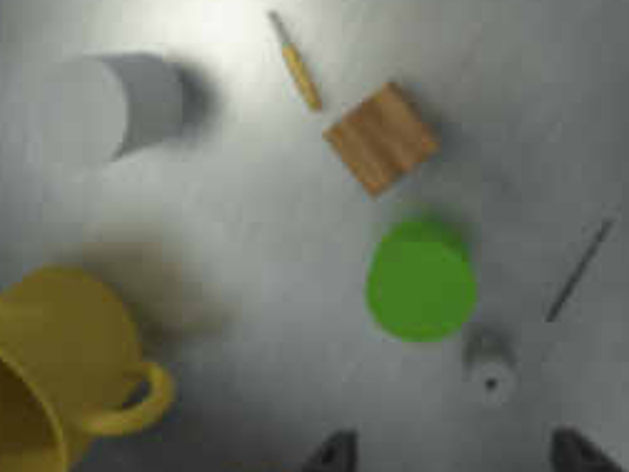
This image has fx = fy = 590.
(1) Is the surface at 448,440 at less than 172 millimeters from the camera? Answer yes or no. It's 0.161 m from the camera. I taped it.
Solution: Yes
